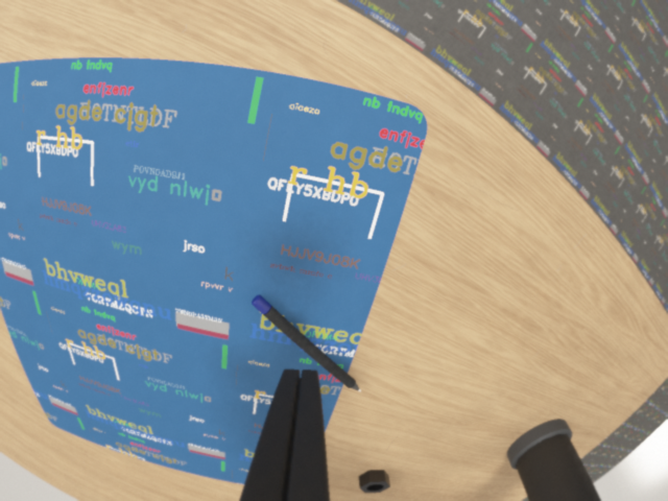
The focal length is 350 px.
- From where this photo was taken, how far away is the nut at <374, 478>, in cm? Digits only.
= 33
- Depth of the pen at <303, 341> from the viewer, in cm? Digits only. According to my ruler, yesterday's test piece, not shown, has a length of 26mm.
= 23.9
